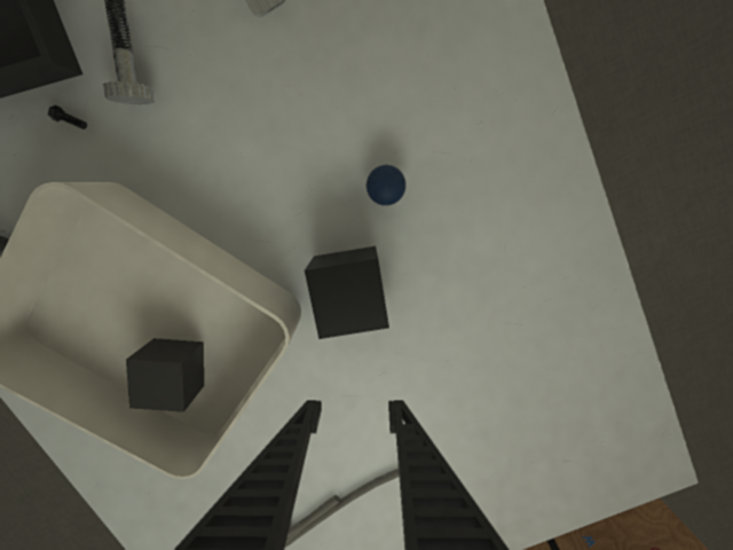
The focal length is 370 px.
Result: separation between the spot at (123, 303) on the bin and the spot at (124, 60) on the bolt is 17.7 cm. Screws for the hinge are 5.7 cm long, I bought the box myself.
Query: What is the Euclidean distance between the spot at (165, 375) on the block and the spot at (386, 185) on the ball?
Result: 21 cm
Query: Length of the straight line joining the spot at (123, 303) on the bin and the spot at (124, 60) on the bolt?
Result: 17.7 cm
